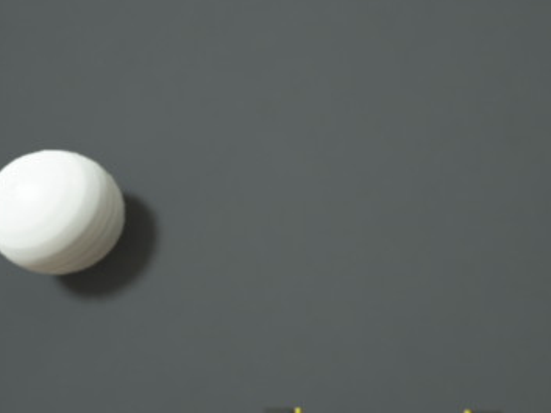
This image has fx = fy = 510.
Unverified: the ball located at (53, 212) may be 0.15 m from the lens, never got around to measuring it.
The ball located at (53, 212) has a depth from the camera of 0.189 m.
